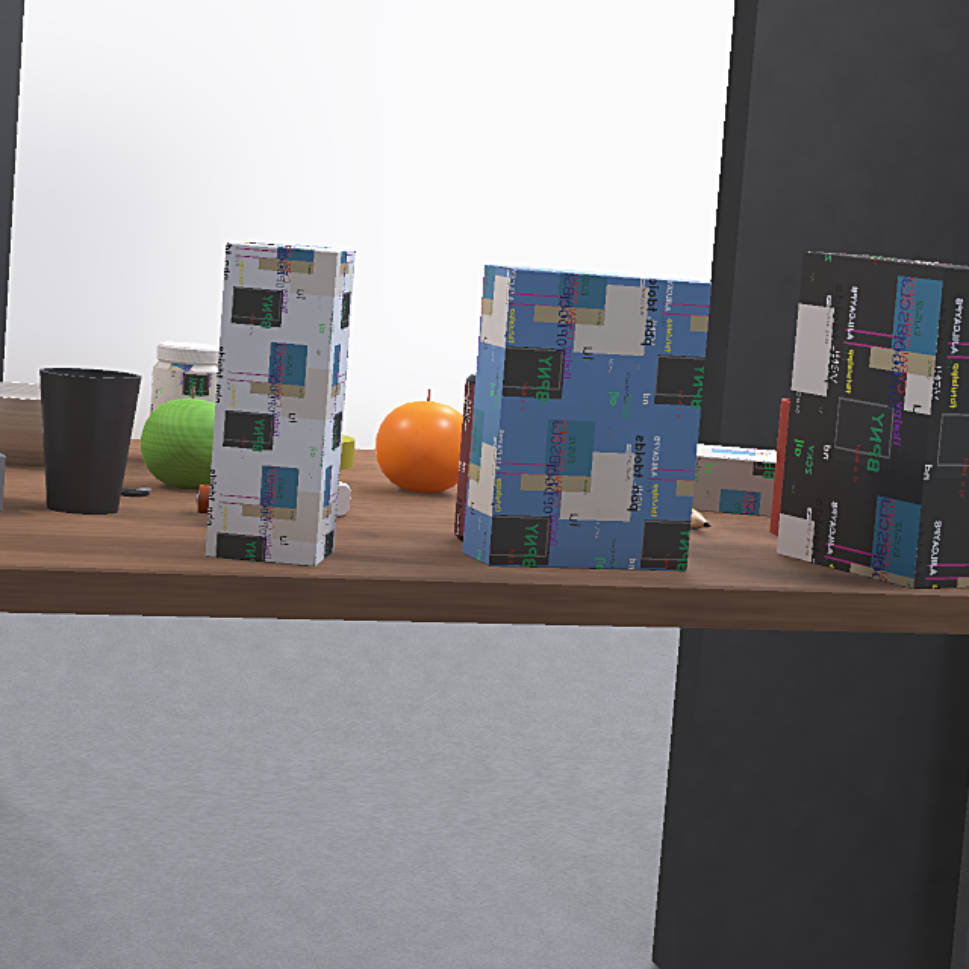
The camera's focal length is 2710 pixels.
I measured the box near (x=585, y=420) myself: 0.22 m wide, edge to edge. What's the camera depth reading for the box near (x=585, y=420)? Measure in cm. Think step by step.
Actual size = 22.0 cm, as given
Edge pixels: (472, 412), (699, 430)
Apparent size = sqrt((699 - 472)^2 + (430 - 412)^2) = 228 px
Depth = focal length * actual size / apparent size = 2710 * 22.0 / 228 = 261.5 cm
